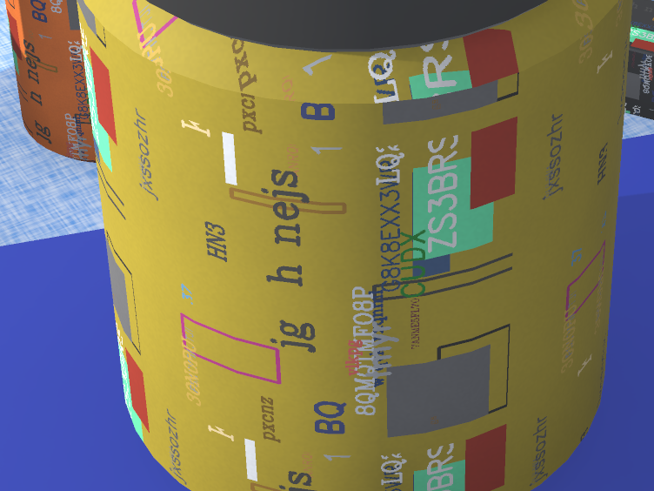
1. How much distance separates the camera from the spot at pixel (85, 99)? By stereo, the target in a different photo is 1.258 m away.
0.936 m
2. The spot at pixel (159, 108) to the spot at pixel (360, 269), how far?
0.039 m
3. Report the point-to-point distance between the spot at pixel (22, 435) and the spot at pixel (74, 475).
0.015 m
